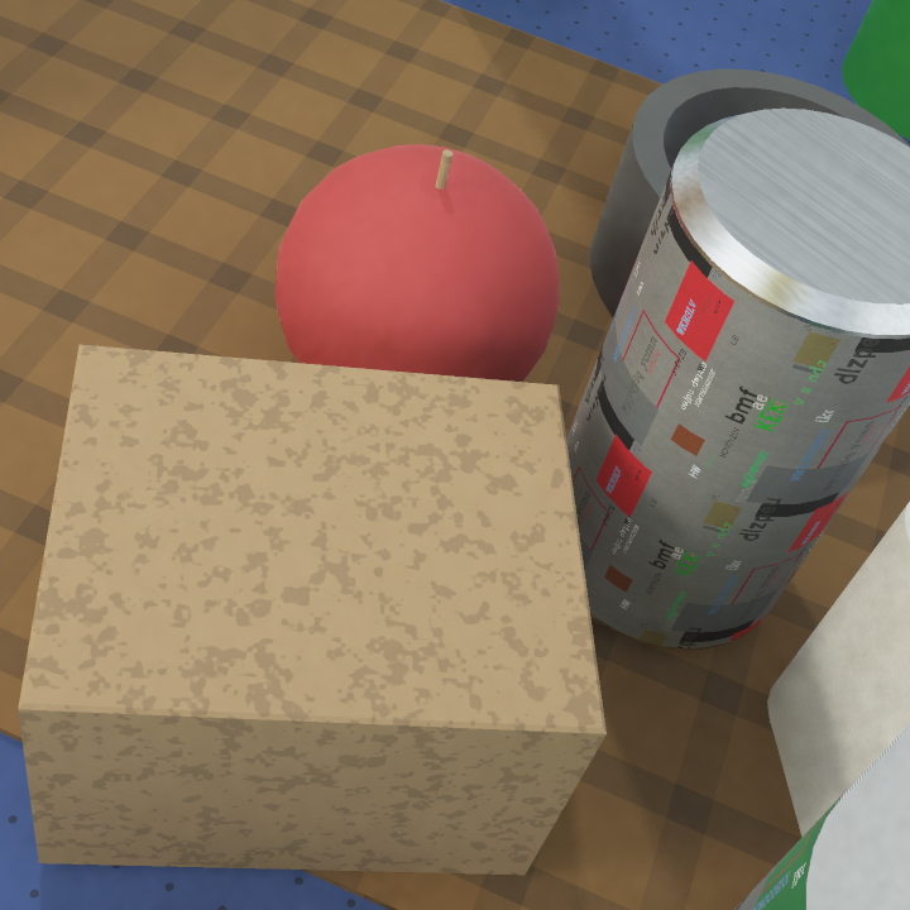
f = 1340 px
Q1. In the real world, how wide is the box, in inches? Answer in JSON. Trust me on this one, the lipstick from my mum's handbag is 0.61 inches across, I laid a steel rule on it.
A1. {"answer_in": 4}

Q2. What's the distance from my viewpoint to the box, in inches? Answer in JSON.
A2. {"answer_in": 9.7}

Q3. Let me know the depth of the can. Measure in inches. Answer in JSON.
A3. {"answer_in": 10.2}

